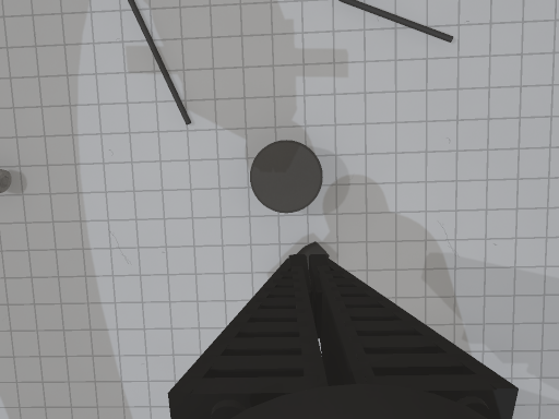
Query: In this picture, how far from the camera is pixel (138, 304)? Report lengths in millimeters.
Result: 232
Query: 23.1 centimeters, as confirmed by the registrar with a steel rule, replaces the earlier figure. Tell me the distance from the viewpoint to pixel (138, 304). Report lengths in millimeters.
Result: 231
